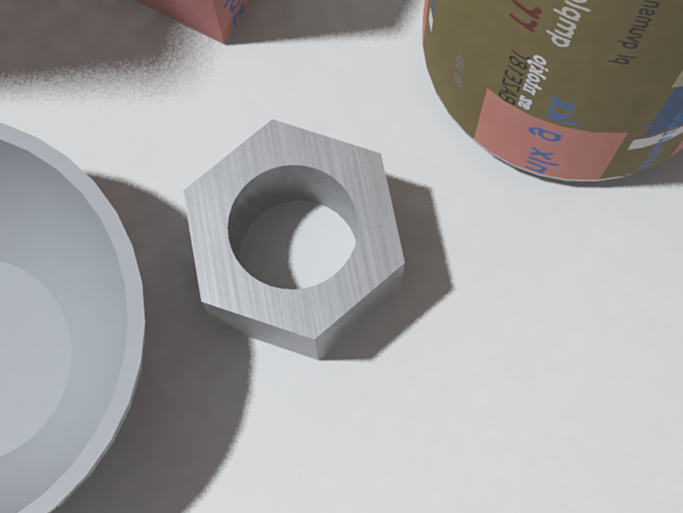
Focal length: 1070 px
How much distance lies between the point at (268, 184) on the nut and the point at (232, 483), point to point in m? 0.059
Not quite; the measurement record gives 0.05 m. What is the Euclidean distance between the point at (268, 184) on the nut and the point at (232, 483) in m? 0.05
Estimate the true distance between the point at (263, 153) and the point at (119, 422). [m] 0.049
